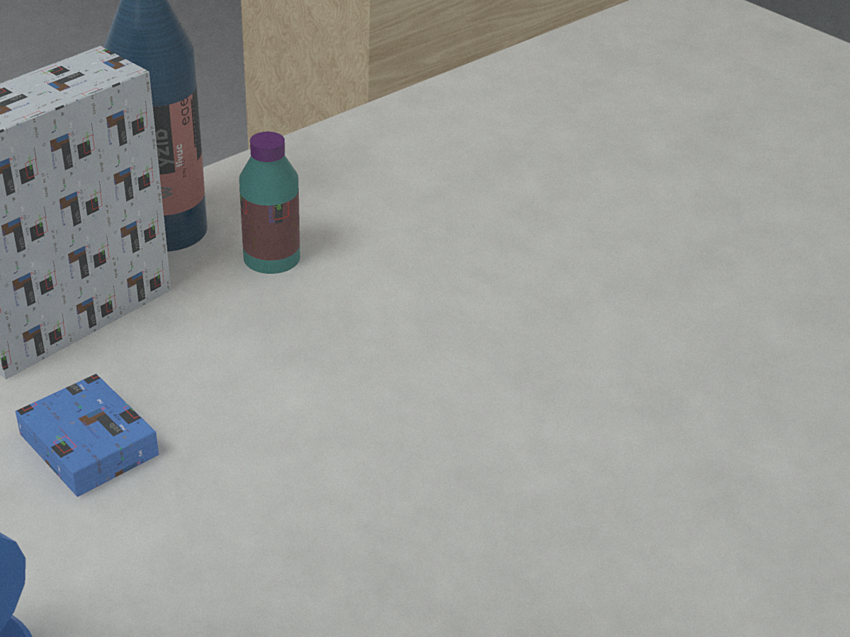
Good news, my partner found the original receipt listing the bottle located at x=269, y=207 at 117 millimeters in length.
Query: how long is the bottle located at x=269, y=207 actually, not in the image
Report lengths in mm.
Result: 117
